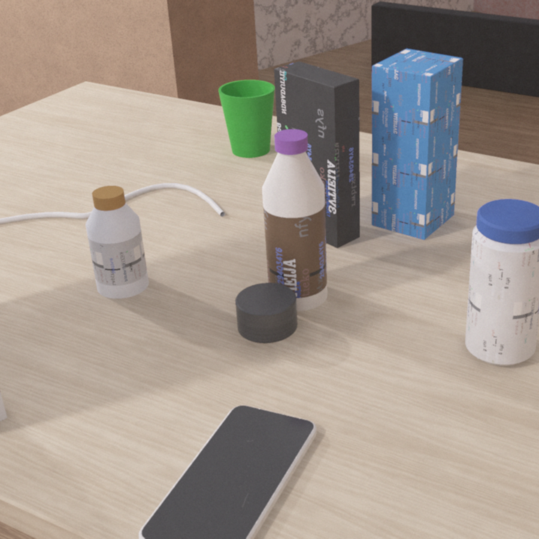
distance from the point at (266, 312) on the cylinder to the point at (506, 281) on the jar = 8.6 inches
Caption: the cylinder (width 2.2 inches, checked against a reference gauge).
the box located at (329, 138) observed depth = 36.3 inches
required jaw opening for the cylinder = 2.2 inches
